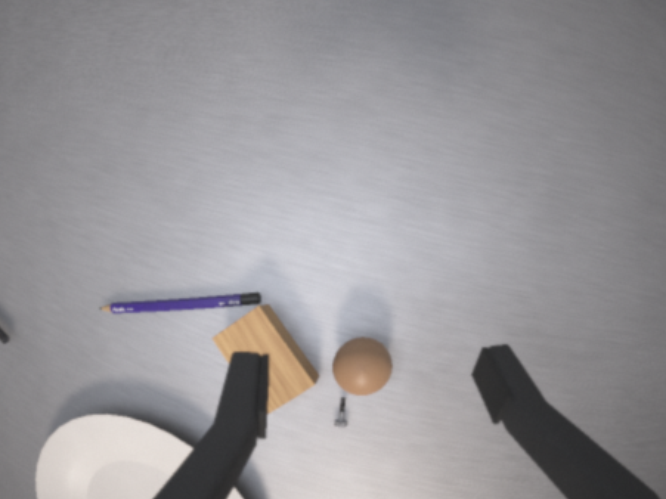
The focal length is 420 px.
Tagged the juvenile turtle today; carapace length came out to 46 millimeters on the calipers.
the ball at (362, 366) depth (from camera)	254 millimeters
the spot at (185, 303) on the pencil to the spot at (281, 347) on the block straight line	86 millimeters
